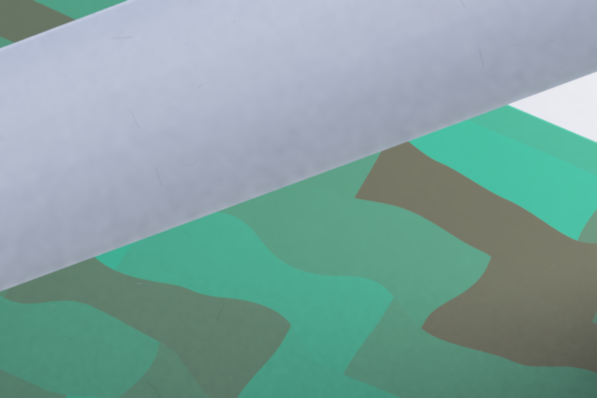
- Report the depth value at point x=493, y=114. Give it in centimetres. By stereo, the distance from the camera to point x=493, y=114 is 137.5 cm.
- 137.5 cm
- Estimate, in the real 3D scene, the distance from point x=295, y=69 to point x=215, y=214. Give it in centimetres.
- 58.8 cm
